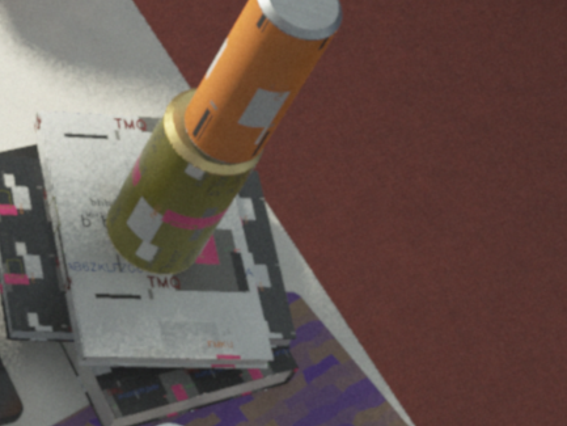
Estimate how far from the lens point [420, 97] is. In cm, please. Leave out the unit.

299

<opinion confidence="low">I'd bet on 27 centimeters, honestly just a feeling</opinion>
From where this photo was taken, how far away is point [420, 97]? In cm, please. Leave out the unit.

299

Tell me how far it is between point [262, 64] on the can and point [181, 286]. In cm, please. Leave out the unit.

22

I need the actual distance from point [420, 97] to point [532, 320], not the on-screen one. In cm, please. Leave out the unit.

30

